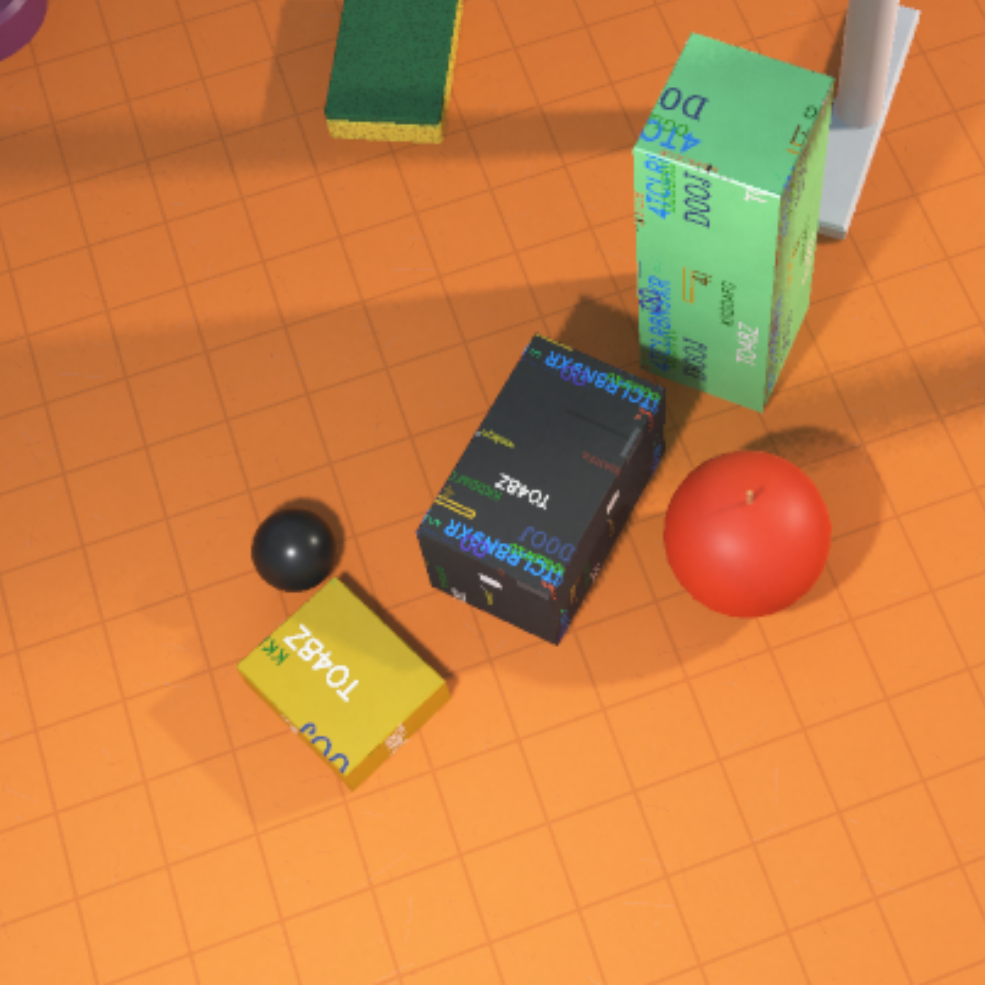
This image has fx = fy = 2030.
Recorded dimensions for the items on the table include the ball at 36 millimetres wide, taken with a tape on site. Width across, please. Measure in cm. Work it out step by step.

Physical span = 3.6 cm (given)
Answer: 3.6 cm
